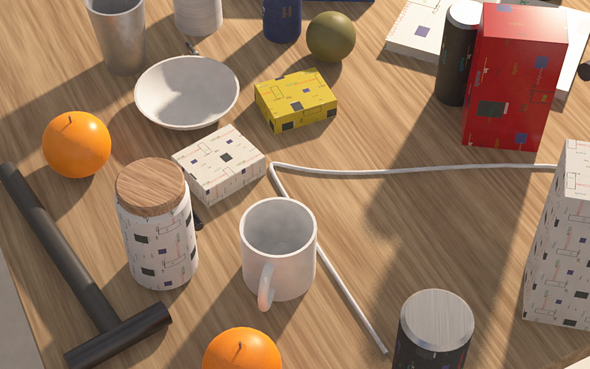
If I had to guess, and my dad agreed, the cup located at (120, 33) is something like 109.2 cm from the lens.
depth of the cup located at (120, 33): 113.3 cm.
